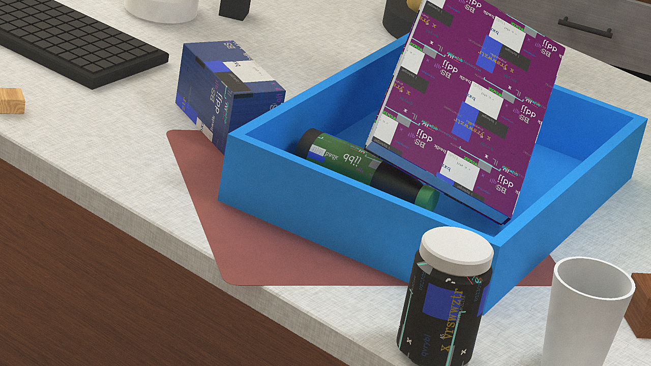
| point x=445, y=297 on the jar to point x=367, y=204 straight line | 19cm |
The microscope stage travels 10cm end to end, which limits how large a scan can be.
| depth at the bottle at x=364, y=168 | 171cm |
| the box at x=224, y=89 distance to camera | 177cm |
